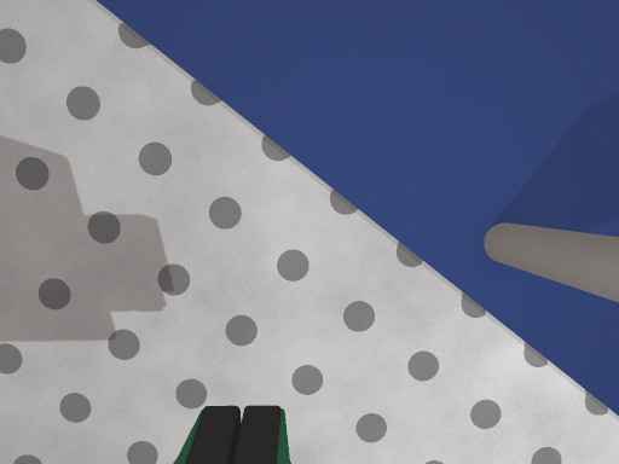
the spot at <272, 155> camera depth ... 16 centimeters
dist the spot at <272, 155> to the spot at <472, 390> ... 13.4 centimeters
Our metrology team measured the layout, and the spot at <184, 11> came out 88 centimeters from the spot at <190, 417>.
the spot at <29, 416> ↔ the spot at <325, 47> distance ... 83.2 centimeters
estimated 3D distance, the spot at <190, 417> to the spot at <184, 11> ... 88 centimeters
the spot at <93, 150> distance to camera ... 16 centimeters
